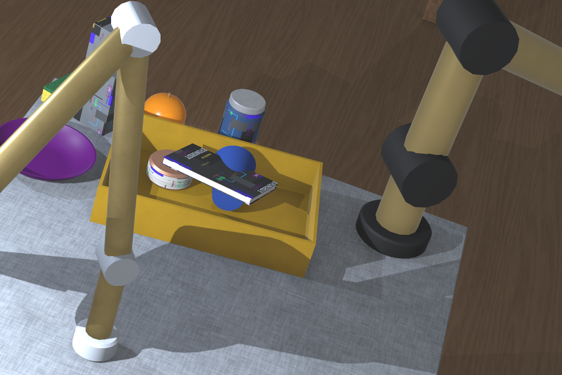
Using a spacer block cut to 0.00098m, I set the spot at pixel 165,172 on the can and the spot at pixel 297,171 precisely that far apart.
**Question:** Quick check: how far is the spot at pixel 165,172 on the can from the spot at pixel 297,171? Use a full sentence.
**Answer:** Roughly 0.26m. The 0.00098m figure must have the wrong number or unit.

